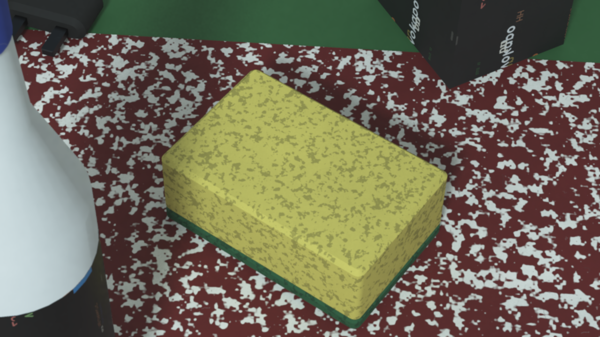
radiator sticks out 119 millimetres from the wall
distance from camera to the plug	690 millimetres
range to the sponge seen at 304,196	586 millimetres
